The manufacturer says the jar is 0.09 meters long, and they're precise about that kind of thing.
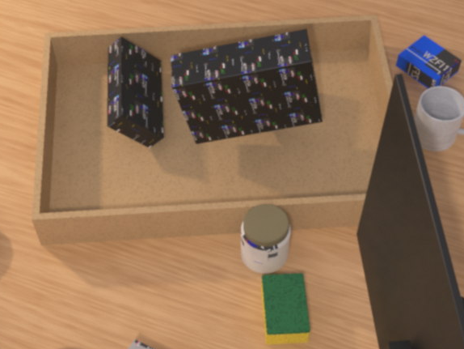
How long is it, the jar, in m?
It's 0.09 meters long.
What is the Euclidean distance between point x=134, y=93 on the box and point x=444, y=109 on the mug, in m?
Straight line: 0.44 meters.
